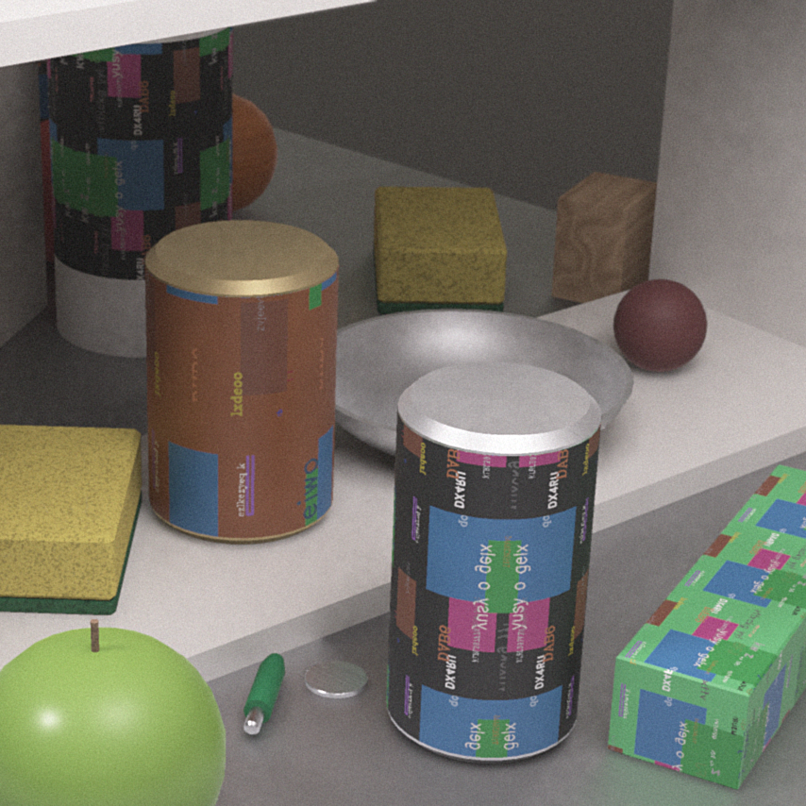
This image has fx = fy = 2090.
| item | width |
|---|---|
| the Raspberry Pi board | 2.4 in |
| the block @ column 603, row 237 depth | 42 in |
